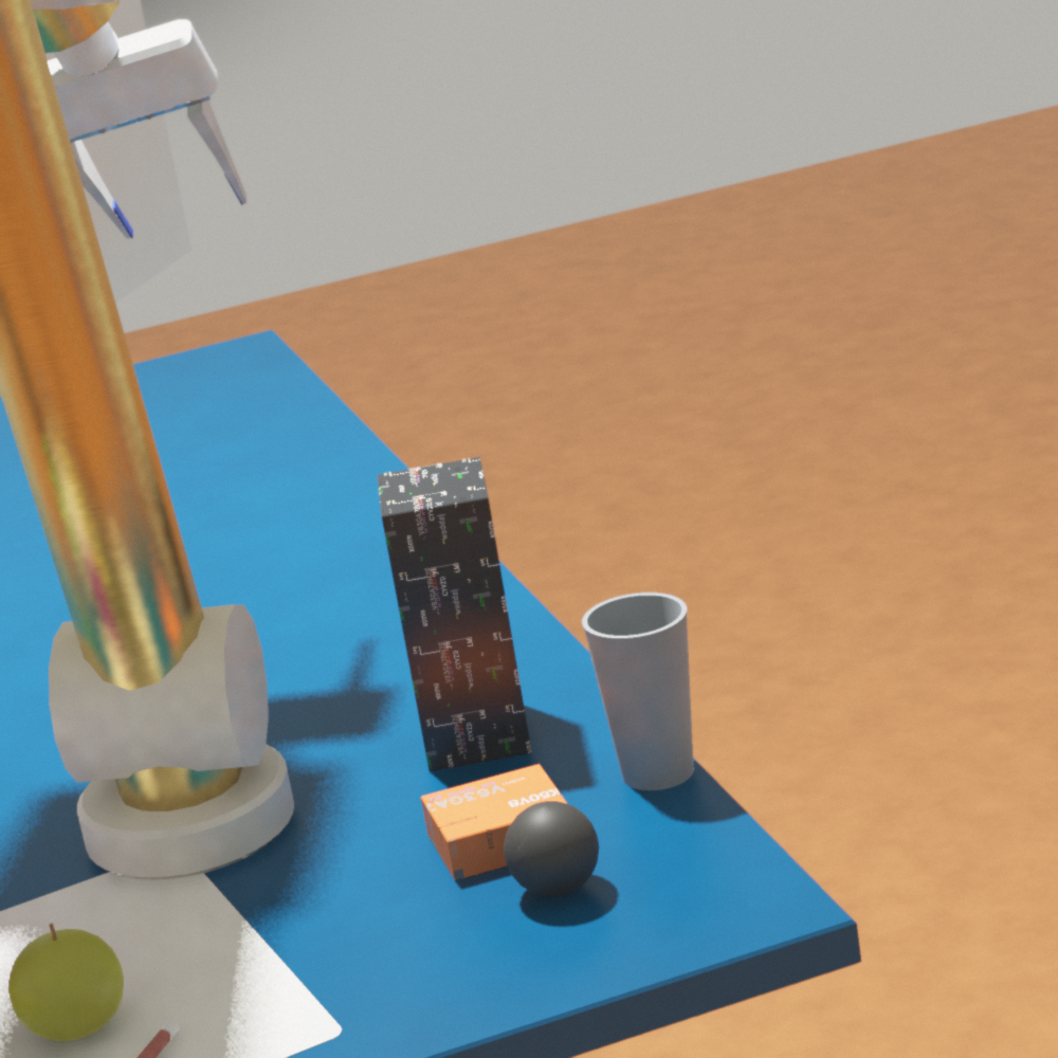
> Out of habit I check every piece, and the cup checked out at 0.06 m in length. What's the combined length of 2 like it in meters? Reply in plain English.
That would be 0.12 m.
